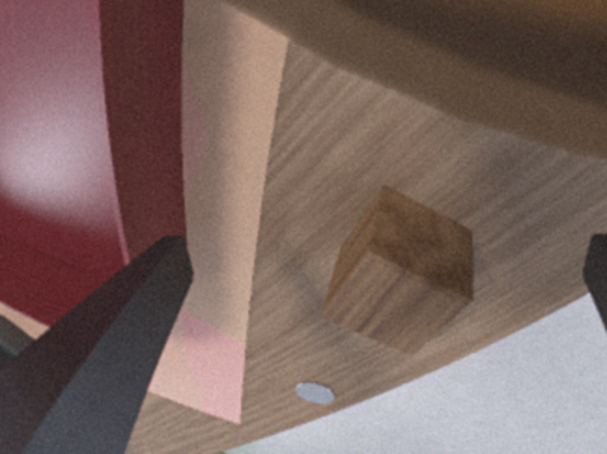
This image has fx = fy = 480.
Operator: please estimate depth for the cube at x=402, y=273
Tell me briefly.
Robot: About 12.8 cm from the camera.
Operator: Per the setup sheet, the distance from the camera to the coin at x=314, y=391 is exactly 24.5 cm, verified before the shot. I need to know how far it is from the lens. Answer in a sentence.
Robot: It's 24.5 cm away.
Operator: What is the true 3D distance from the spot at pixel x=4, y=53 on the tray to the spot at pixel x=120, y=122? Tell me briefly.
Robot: 8.7 cm
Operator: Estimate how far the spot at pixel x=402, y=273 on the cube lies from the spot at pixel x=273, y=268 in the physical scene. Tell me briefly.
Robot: Straight line: 7.5 cm.
